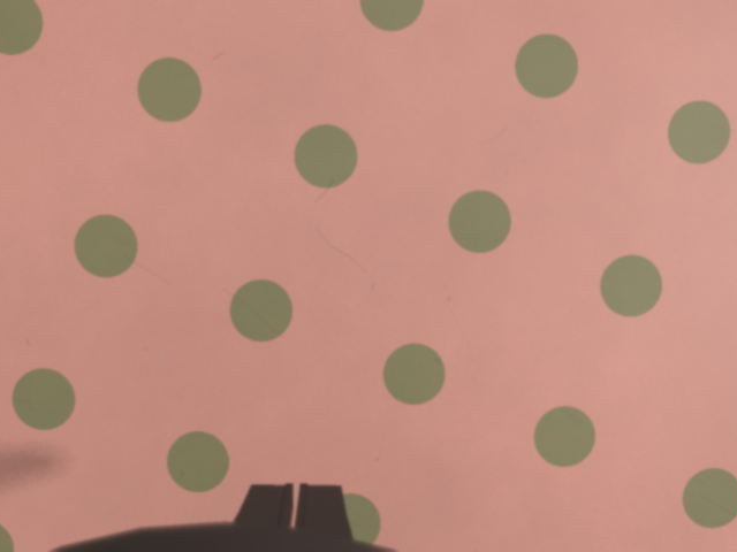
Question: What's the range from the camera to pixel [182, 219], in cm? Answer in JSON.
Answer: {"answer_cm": 18.6}

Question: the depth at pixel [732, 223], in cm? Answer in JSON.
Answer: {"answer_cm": 19.4}

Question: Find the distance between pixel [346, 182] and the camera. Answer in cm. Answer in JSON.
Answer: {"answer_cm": 18.8}

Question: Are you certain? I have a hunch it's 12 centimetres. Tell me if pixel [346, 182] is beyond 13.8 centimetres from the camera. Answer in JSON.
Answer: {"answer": true}

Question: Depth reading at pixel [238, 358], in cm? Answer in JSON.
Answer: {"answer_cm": 18.8}

